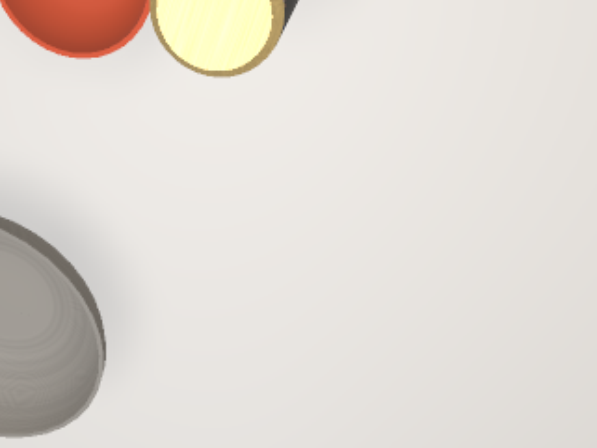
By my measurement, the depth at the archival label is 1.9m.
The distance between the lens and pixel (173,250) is 0.55m.
